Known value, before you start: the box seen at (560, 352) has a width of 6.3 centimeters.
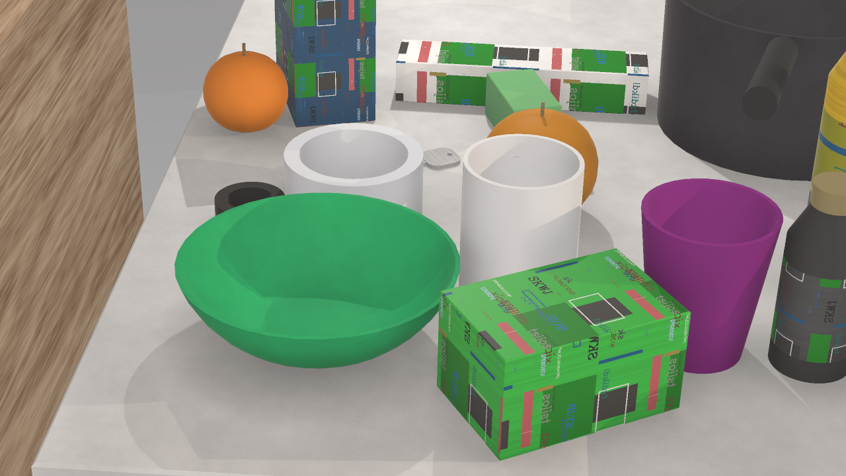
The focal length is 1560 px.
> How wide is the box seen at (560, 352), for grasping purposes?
6.3 centimeters, as you mentioned.
